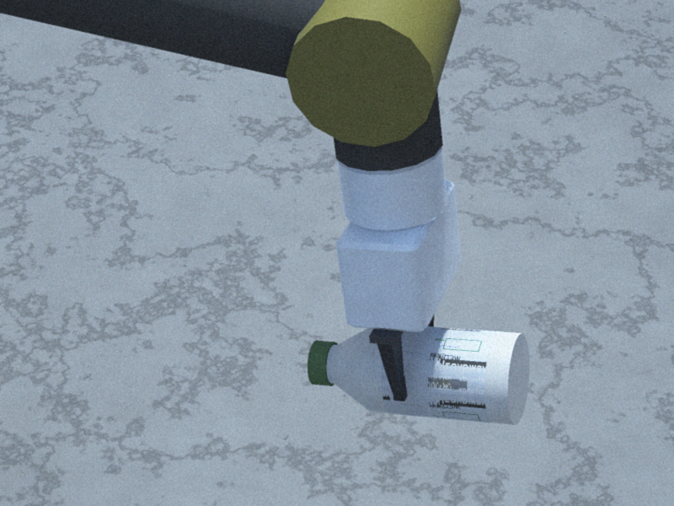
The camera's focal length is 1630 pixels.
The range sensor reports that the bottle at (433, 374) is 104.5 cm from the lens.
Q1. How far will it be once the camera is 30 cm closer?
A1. That comes to 74.5 cm.

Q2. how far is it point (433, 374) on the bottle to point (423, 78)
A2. Straight line: 21.6 cm.

